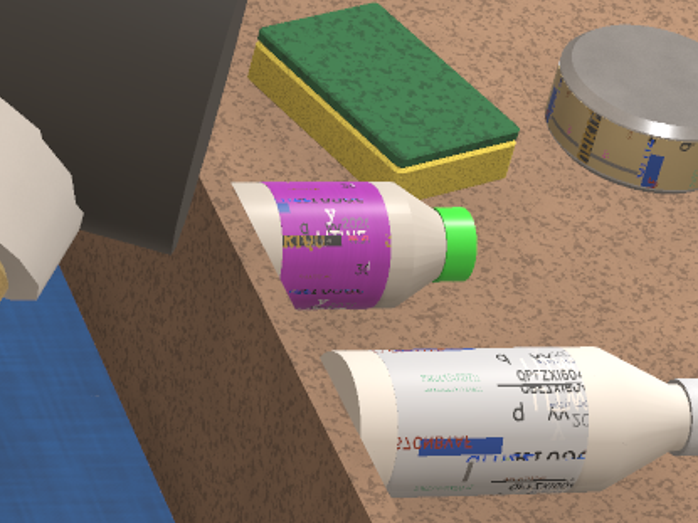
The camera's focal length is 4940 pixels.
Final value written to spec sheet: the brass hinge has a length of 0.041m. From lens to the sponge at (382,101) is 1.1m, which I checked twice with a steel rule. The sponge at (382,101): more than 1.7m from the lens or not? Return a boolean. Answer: False
